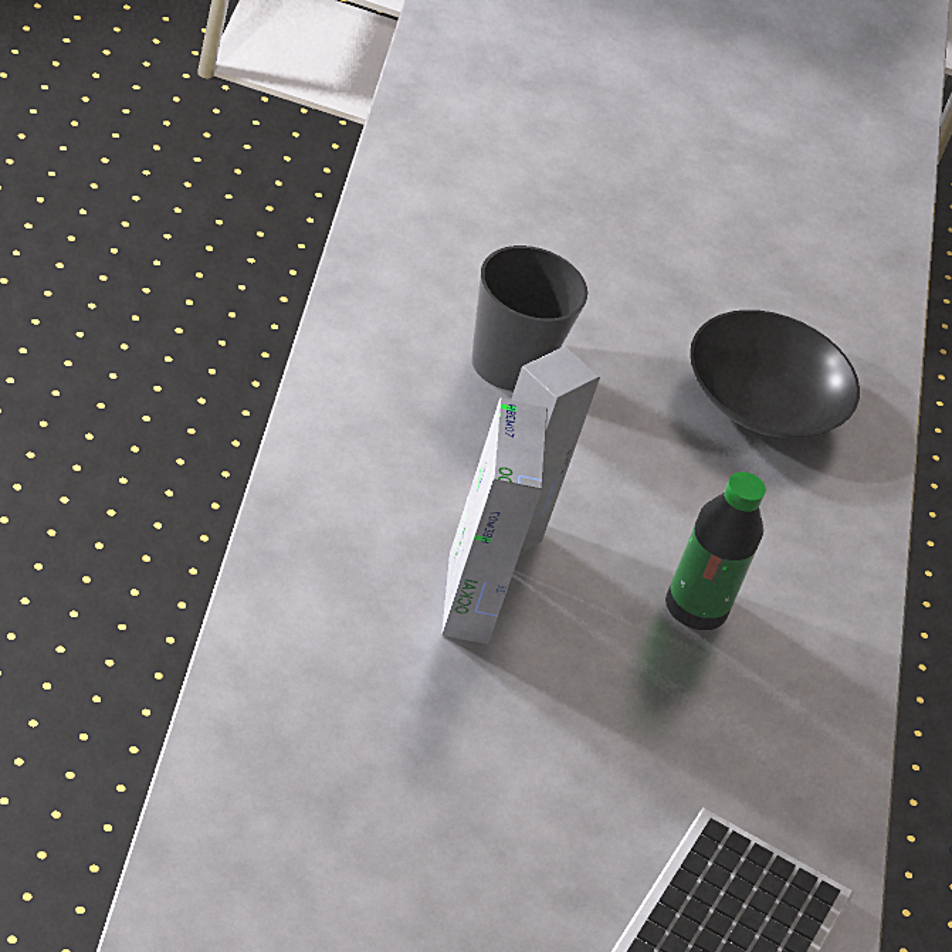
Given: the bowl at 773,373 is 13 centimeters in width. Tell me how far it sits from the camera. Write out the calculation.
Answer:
Physical size ≈ 13.0 cm, as given
Endpoints: (694, 335), (851, 413)
Apparent size = √((851 - 694)² + (413 - 335)²) = 175 px
Focal length ≈ 2830 px
Depth = focal length · physical size / apparent size = 2830 · 13.0 / 175 = 210.2 cm
